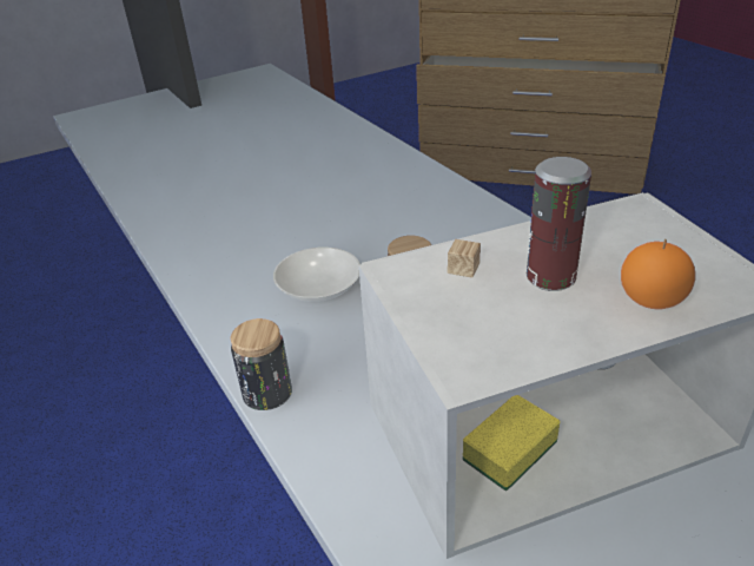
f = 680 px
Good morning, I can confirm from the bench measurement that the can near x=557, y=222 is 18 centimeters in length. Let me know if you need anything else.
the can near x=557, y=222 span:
18 centimeters
